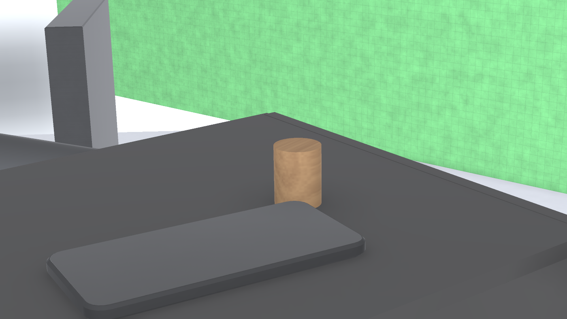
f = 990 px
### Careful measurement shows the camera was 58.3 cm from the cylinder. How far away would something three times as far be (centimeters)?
174.9 cm.

